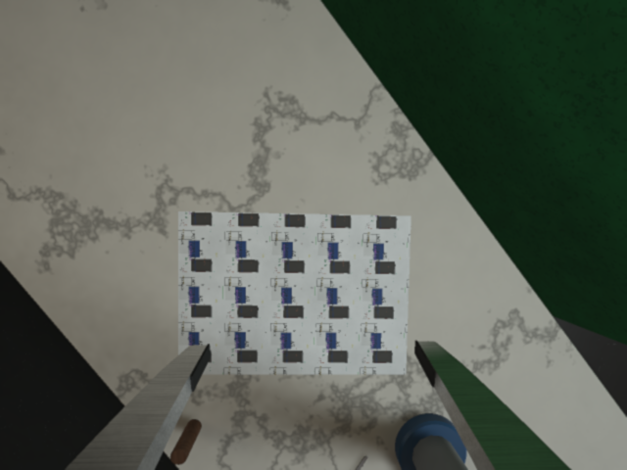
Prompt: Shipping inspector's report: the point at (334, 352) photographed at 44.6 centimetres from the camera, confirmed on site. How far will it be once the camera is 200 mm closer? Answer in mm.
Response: 246

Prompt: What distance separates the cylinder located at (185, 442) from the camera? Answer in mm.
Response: 398

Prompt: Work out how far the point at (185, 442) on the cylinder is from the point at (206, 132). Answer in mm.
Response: 371

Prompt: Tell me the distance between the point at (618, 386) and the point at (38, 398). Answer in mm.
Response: 1947

